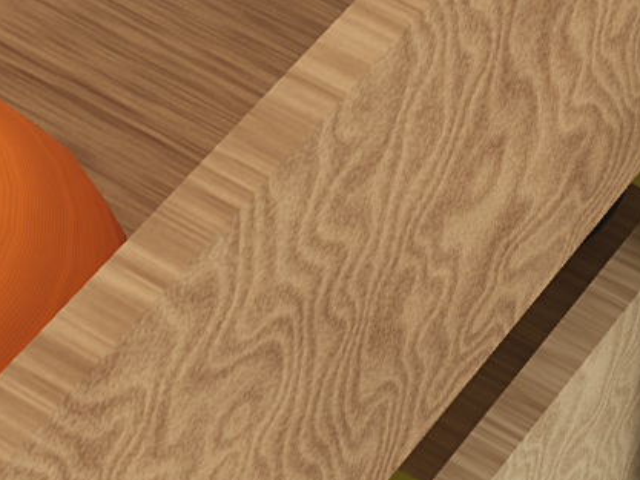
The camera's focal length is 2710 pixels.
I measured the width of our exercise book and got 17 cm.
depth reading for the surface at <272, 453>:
36.4 cm
